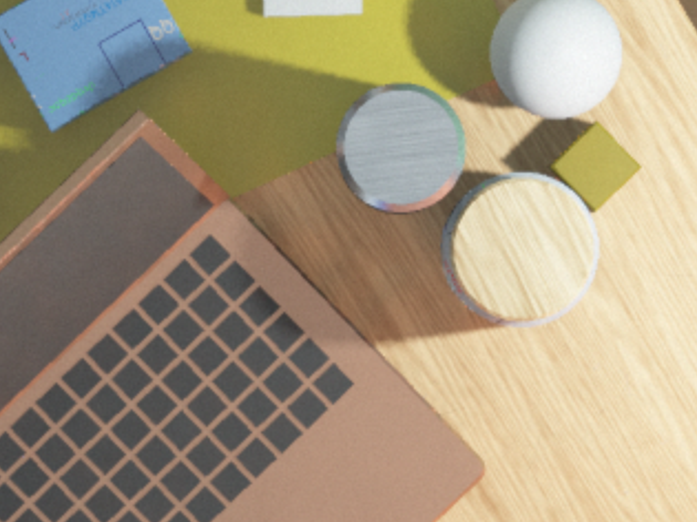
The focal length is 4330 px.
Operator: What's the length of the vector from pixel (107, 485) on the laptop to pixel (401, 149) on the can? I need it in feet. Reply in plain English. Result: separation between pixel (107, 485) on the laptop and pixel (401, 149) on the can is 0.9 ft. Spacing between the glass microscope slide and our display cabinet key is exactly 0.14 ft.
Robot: It's 0.9 ft, as stated.
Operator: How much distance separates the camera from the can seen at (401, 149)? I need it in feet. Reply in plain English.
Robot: The camera is 7.6 ft from the can seen at (401, 149).
